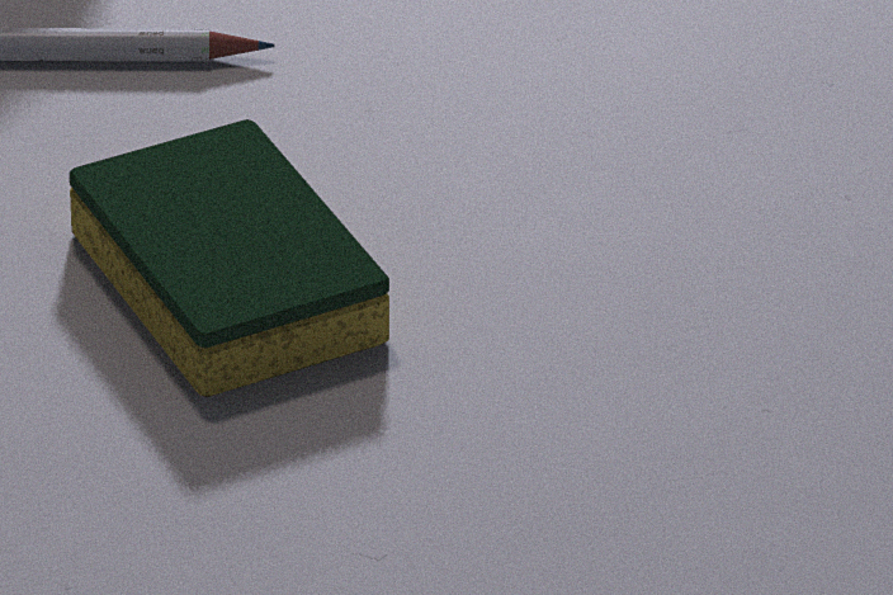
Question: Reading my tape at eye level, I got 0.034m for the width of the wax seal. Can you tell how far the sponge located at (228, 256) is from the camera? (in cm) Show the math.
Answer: Real size ≈ 7.5 cm
Opposite edges: (142, 323), (312, 190)
Size in the image = √((312 - 142)² + (323 - 190)²) = 216 px
Focal length ≈ 5180 px
Distance = focal length × real size / size in the image = 5180 × 7.5 / 216 = 179.9 cm
